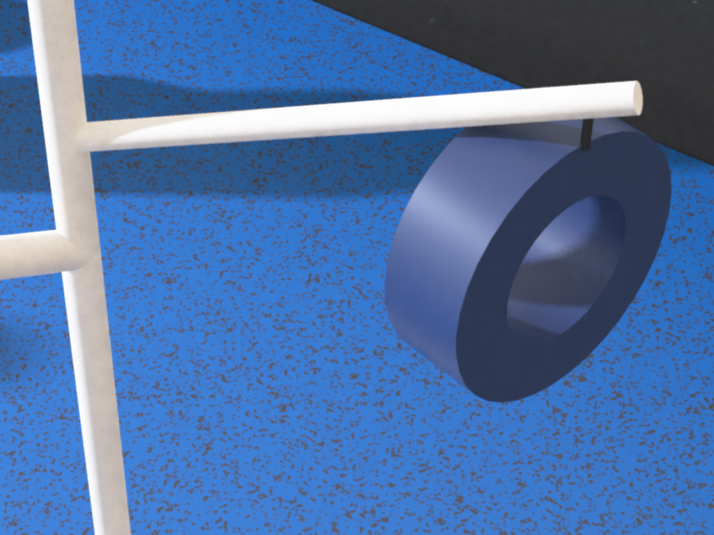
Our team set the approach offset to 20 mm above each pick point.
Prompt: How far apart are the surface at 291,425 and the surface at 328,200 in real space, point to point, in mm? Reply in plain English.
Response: It comes to 153 mm.

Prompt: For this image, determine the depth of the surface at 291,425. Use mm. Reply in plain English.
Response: It's 707 mm away.

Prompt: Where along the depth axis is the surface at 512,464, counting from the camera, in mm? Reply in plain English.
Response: The surface at 512,464 sits about 692 mm away.

